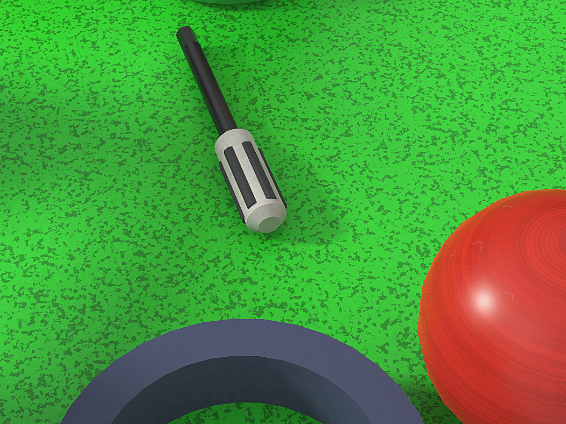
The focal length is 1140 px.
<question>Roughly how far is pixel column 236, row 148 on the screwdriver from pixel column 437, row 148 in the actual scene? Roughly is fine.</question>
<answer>~7 centimetres</answer>
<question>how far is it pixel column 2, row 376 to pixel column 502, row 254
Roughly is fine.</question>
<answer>~15 centimetres</answer>
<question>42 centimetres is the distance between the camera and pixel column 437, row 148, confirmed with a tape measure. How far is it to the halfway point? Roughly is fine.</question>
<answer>21 centimetres</answer>
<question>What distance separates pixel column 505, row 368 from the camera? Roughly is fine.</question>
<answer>~29 centimetres</answer>
